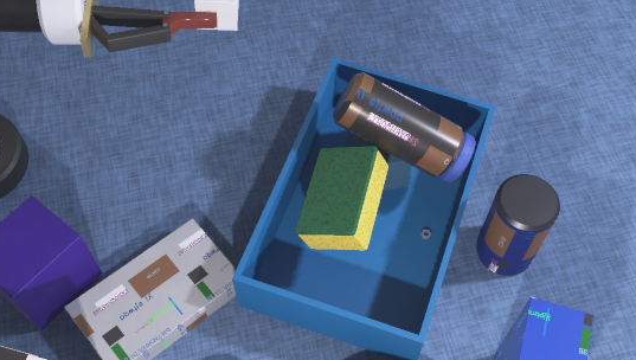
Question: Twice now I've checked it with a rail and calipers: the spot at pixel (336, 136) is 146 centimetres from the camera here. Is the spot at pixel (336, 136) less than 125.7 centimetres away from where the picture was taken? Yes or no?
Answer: no

